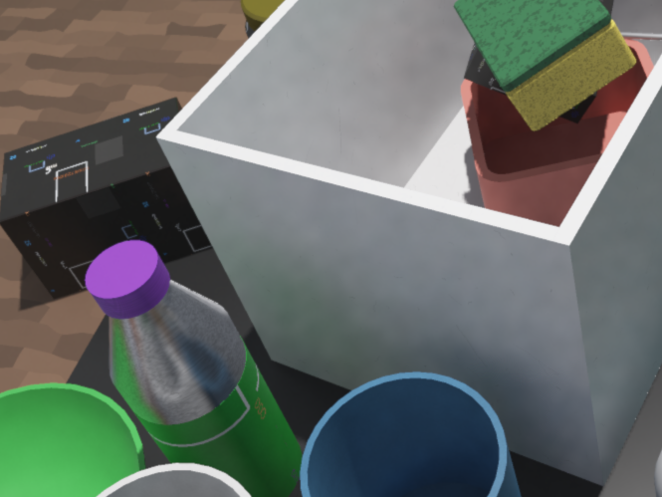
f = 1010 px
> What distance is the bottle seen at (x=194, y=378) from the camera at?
around 41.9 cm
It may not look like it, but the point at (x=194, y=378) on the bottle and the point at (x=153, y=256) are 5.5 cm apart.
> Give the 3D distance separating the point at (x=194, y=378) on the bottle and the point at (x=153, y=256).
5.5 cm
